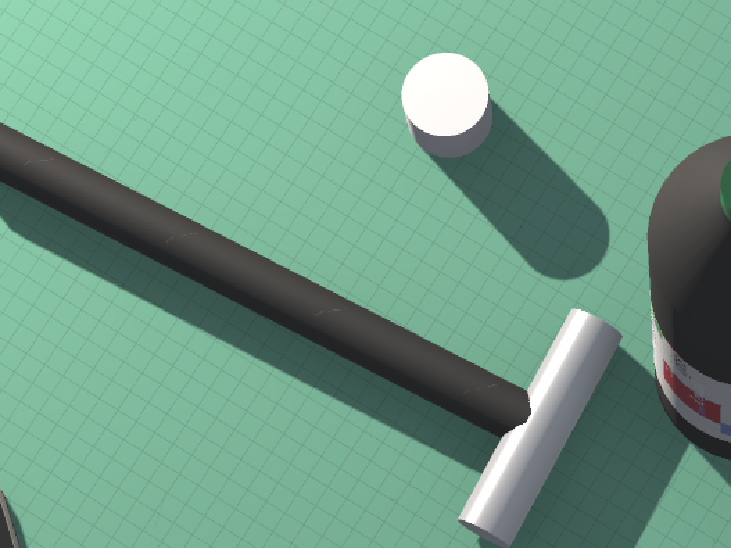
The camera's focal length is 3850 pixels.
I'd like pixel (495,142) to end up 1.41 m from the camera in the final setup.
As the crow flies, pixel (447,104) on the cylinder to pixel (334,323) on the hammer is 0.11 m.
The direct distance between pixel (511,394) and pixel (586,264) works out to 0.08 m.
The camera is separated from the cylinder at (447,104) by 1.77 m.
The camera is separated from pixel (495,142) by 1.8 m.
